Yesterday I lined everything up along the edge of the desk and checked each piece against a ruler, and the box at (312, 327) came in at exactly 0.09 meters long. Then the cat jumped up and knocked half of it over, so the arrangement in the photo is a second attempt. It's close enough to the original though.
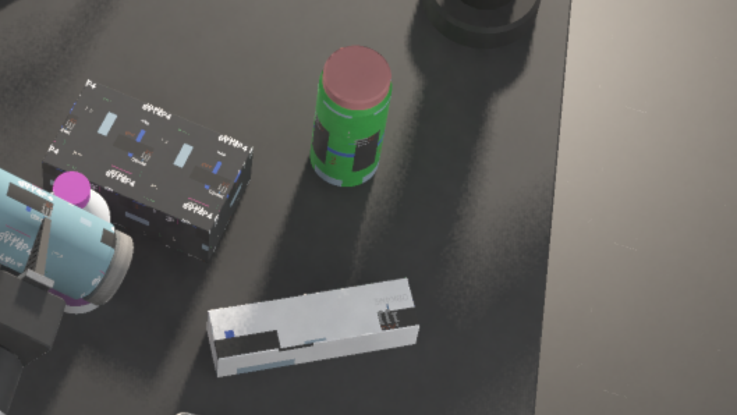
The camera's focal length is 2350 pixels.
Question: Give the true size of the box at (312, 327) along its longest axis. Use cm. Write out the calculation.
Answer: Physical span = 9.0 cm (as stated)
There's nothing to calculate: the length is 9.0 cm.
